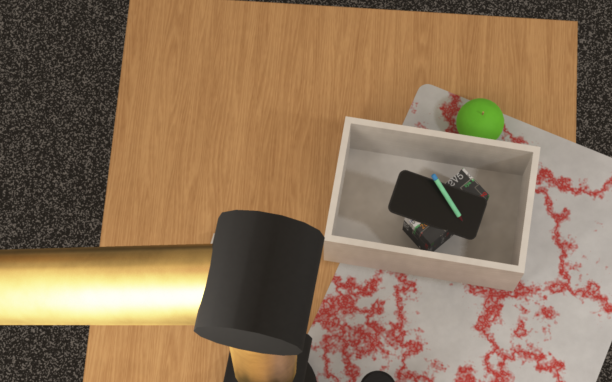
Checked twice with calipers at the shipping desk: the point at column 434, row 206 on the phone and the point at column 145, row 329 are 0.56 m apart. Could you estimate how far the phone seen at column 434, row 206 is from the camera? 2.37 m.
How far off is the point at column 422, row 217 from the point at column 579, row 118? 1.16 m.
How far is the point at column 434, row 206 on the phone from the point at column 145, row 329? 0.56 m.
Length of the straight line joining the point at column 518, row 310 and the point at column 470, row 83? 0.44 m.
